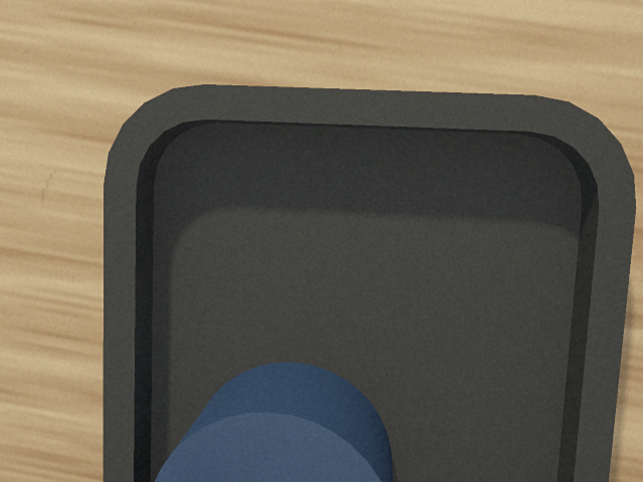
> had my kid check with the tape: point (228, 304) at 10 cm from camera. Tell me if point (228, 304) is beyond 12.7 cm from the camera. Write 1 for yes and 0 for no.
0
